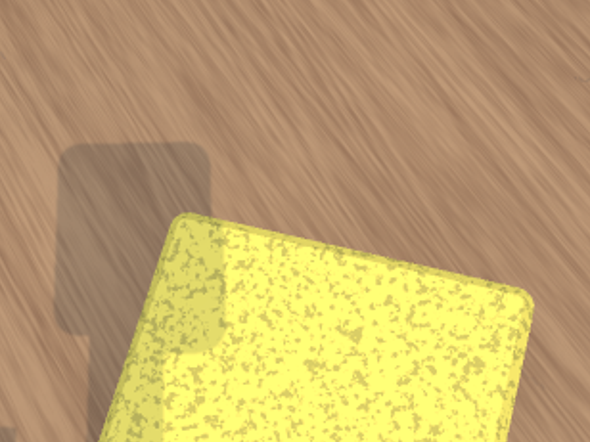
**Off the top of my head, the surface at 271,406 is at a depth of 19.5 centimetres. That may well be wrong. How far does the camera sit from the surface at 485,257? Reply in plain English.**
It's about 19.6 centimetres away.

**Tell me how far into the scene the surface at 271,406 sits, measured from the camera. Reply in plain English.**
I'd estimate 16.3 centimetres.

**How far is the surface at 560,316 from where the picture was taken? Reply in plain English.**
I'd estimate 19 centimetres.

